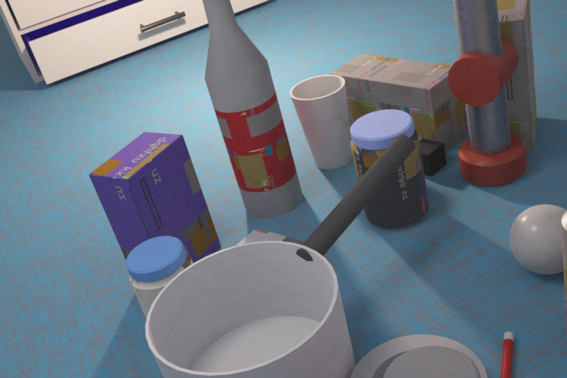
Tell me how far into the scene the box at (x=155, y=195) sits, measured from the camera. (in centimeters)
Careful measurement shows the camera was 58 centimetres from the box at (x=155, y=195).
58 centimetres
